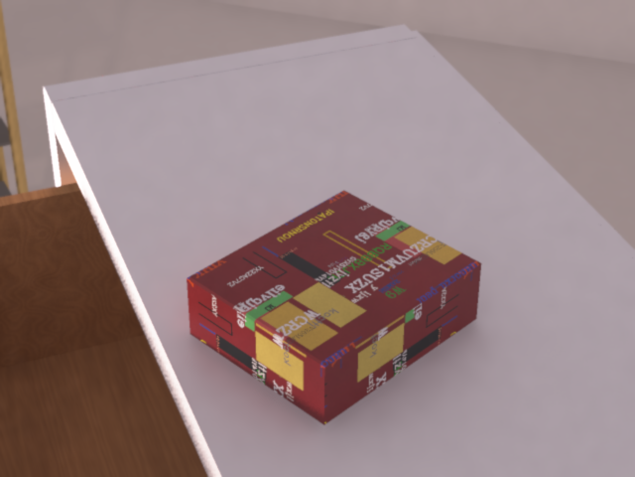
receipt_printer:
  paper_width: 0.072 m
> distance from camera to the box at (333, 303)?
about 0.486 m
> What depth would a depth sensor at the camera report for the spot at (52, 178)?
about 3.455 m
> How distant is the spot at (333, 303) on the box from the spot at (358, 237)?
about 0.043 m
